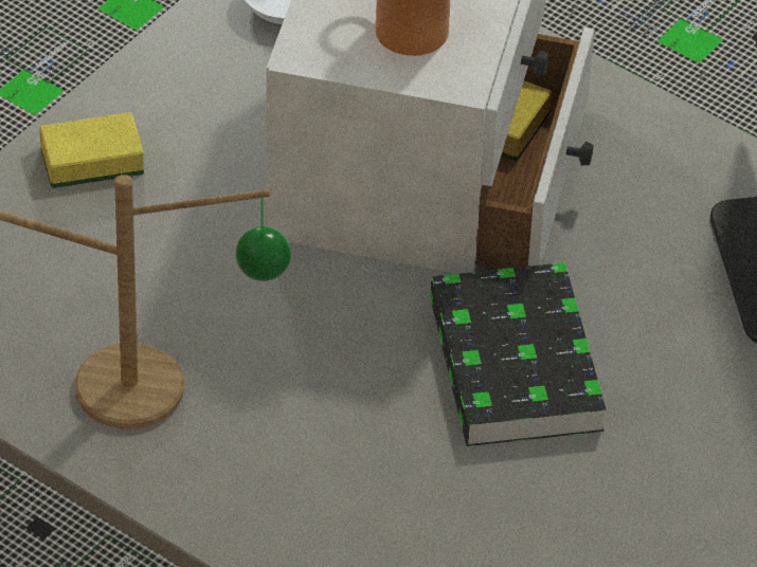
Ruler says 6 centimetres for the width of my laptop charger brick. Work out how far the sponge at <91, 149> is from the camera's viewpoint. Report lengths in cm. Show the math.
Actual size ~ 7.6 cm
Edges: (87, 118), (96, 181)
Size in pixels = sqrt((96 - 87)**2 + (181 - 118)**2) = 64 px
Focal length ~ 3820 px
Distance from the camera = focal length * actual size / size in pixels = 3820 * 7.6 / 64 = 453.6 cm
